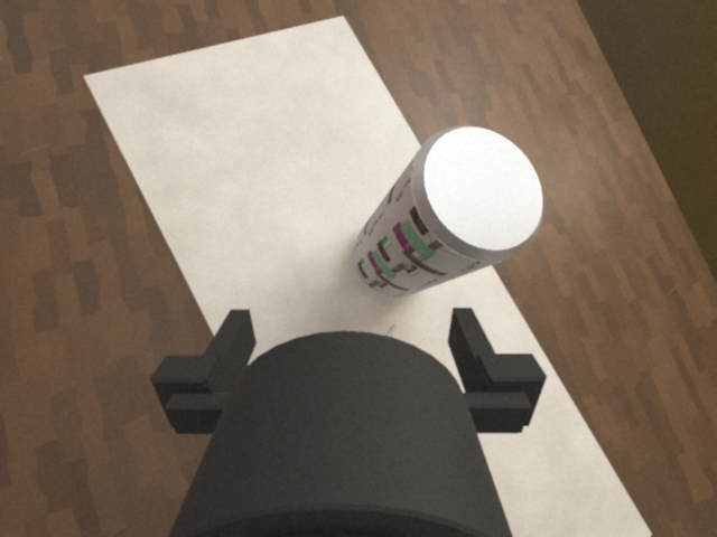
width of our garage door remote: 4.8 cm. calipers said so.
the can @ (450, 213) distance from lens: 13.5 cm
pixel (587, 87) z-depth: 35.7 cm
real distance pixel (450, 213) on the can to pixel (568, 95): 32.6 cm
